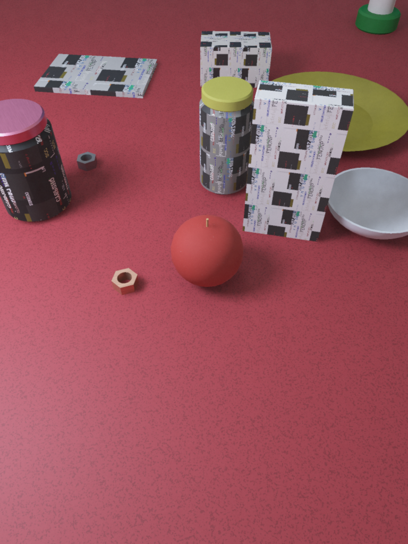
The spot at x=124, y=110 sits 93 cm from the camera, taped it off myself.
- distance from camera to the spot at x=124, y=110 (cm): 93
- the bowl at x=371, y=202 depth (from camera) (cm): 73
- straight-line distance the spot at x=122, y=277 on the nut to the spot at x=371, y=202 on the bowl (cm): 42
